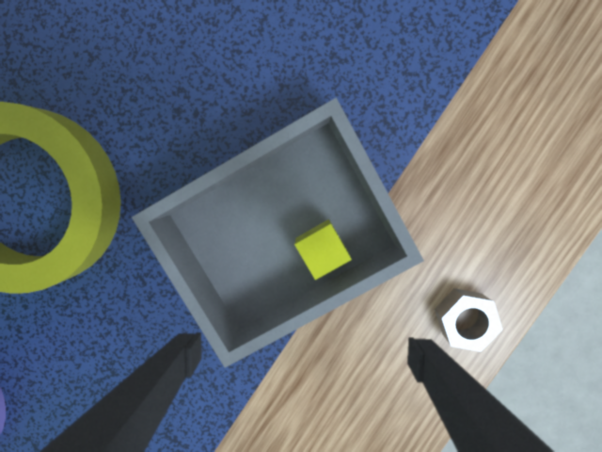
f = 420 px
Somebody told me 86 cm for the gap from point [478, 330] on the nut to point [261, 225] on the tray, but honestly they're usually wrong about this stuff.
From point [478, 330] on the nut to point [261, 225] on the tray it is 15.2 cm.
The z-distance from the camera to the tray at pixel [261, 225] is 26.1 cm.
